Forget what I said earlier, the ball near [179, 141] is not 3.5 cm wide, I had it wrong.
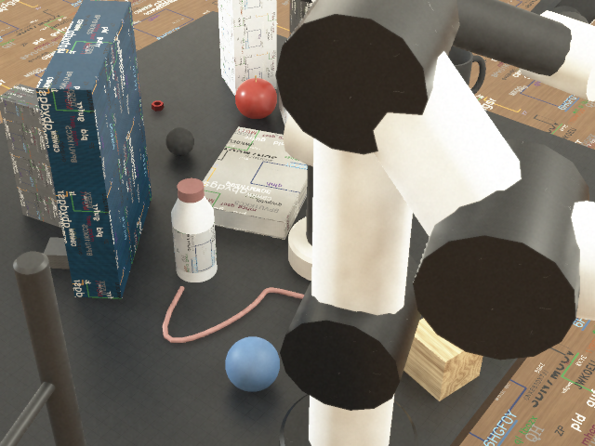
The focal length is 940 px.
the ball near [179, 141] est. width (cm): 3.8
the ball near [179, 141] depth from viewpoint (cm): 129.2
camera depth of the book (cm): 122.1
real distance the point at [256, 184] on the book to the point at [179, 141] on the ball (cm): 14.4
